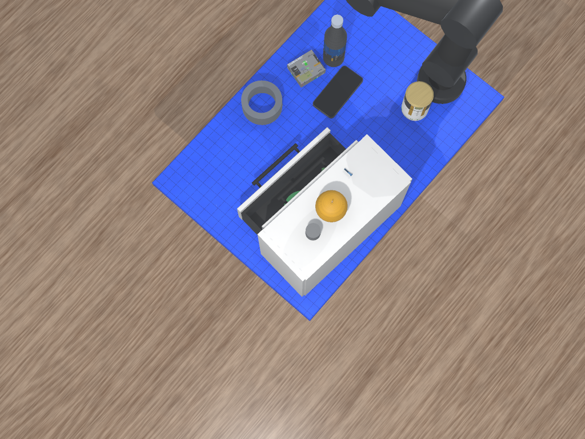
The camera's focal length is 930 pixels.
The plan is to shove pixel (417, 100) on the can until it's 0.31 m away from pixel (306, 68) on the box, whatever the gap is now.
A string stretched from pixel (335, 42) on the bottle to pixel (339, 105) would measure 0.19 m.
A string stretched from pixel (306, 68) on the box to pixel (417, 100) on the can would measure 0.33 m.
